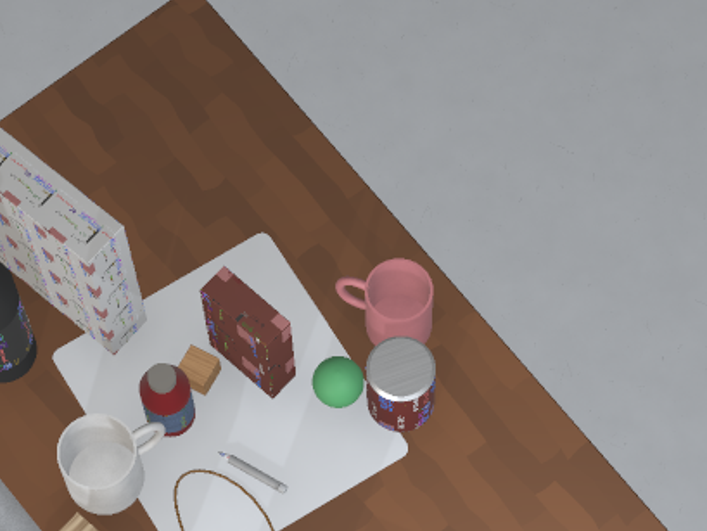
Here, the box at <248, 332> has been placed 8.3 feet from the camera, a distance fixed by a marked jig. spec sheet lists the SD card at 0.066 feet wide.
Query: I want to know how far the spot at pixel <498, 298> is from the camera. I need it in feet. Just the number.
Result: 11.5
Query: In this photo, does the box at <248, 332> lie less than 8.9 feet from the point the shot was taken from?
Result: Yes.
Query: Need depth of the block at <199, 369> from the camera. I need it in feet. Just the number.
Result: 8.7
